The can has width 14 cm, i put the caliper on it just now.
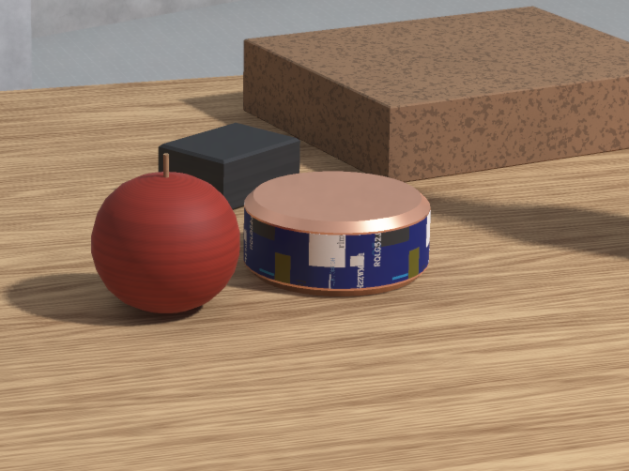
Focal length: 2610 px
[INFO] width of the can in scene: 14 cm
